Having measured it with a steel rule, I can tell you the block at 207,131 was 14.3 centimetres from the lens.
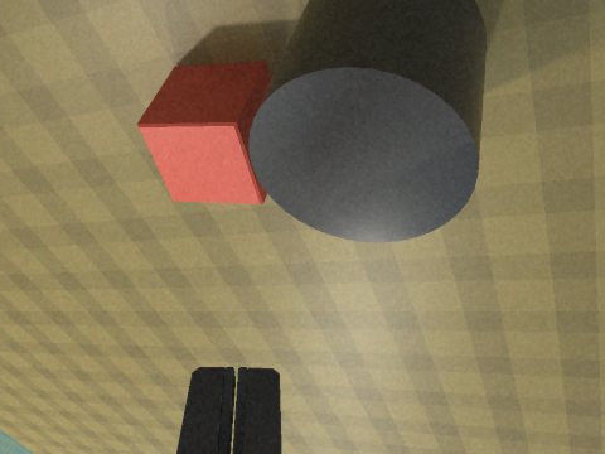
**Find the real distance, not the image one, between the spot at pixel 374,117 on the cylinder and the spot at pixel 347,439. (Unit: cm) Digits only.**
25.8

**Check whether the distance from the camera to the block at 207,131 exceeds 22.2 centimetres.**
No.

